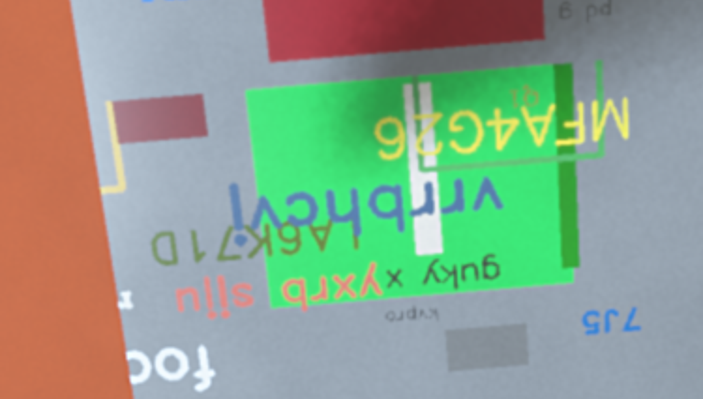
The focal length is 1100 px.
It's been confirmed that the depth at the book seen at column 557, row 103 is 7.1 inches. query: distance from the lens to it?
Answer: The camera is 7.1 inches from the book seen at column 557, row 103.
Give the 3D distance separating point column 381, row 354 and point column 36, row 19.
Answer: It comes to 3.3 inches.
